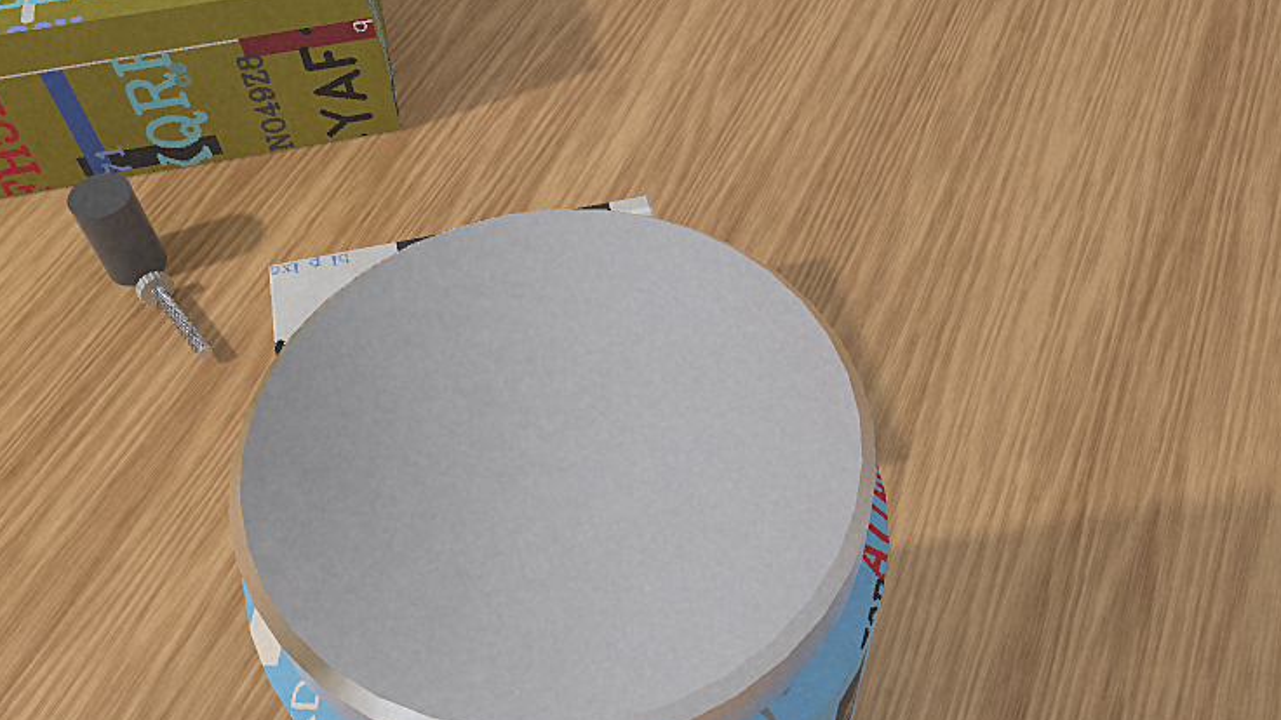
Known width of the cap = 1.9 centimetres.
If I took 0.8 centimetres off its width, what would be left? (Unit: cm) 1.1 centimetres
